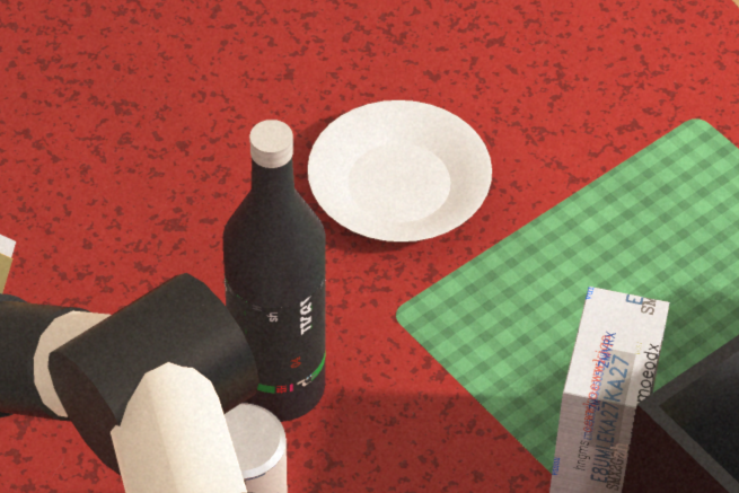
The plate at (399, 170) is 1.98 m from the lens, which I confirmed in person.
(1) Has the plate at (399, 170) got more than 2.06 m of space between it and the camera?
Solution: no
